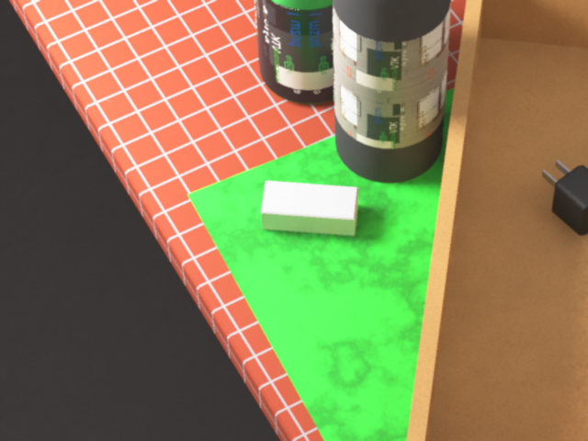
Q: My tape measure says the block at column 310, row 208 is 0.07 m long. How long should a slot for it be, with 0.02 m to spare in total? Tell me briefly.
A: That would be 0.09 m.
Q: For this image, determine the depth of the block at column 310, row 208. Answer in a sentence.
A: Along the camera's viewing axis, the block at column 310, row 208 is 1.39 m out.
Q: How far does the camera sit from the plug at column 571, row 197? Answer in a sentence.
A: Seen from the camera, the plug at column 571, row 197 lies at a depth of 1.36 m.
